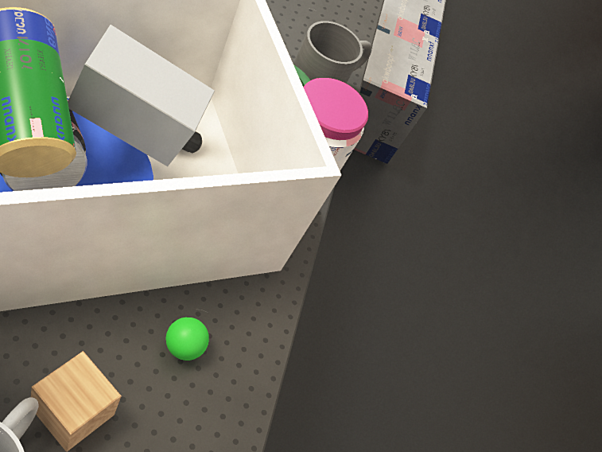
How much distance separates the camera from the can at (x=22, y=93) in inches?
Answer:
20.8 inches
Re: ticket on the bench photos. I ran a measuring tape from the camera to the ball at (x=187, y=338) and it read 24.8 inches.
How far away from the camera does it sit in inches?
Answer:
24.8 inches
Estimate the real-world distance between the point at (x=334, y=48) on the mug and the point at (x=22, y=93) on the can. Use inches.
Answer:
19 inches
